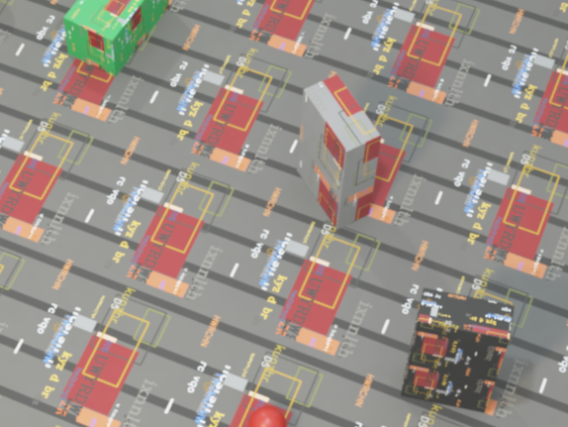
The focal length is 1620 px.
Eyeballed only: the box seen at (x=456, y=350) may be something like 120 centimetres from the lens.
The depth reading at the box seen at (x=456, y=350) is 162 centimetres.
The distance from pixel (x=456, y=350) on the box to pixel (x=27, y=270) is 49 centimetres.
